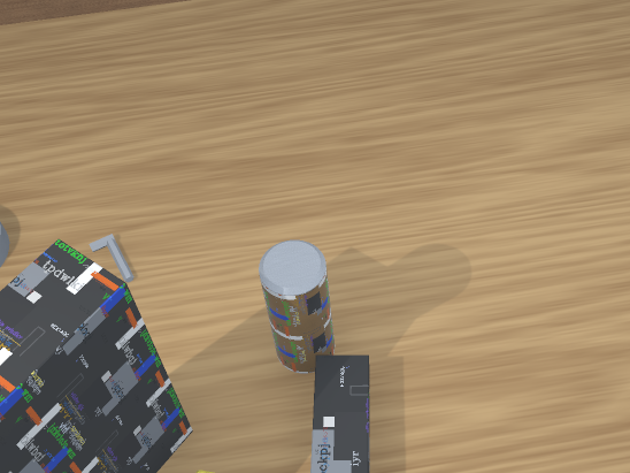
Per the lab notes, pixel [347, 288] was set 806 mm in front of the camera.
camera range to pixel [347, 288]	806 mm
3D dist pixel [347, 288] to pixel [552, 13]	465 mm
